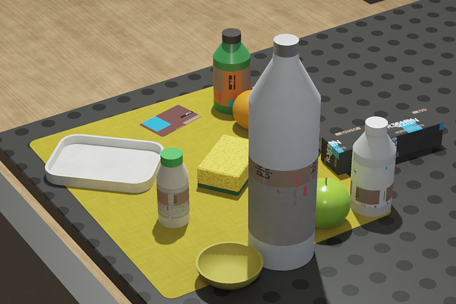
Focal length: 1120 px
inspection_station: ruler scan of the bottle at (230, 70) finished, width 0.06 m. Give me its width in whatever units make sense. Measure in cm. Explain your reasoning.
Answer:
True span ≈ 6.0 cm (given)
No estimate is needed, so the answer is 6.0 cm.
